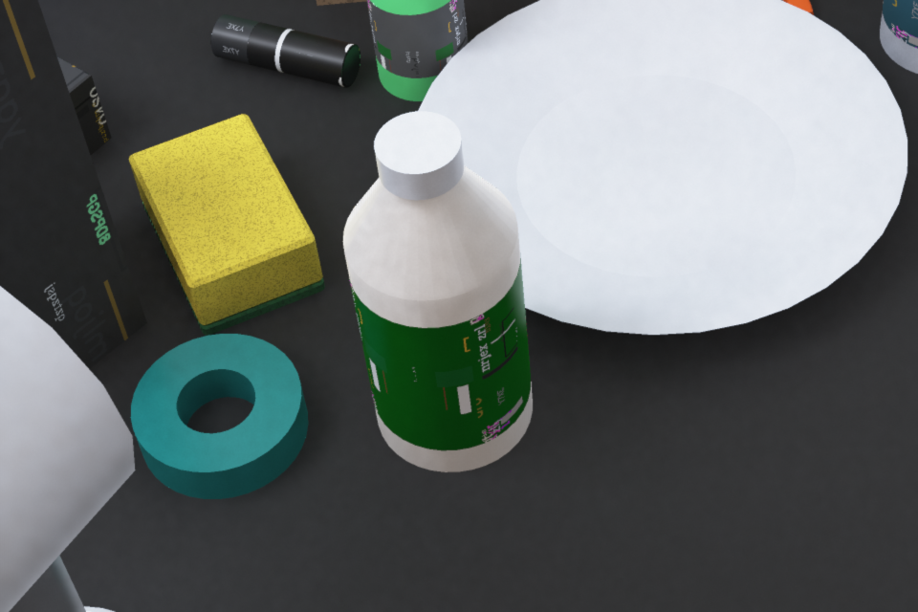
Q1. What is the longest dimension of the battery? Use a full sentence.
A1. The span of the battery along its longest direction is 0.073 m.

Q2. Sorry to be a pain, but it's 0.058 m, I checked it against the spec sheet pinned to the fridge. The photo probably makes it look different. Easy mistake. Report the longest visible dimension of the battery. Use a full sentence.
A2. The true length of the battery, not its pixel size, is 0.058 m.

